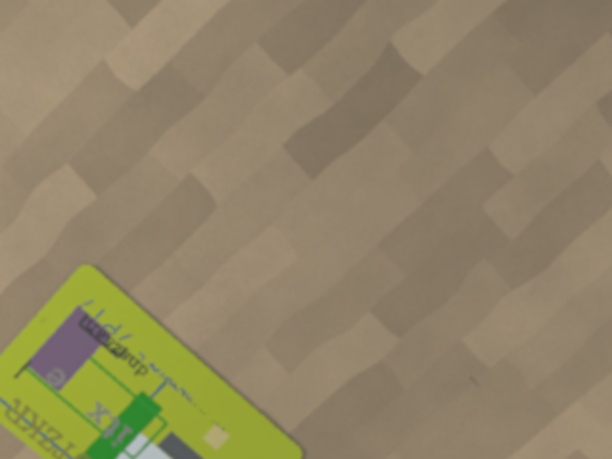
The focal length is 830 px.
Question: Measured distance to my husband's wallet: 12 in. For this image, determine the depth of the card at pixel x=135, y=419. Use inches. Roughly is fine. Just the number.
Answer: 9

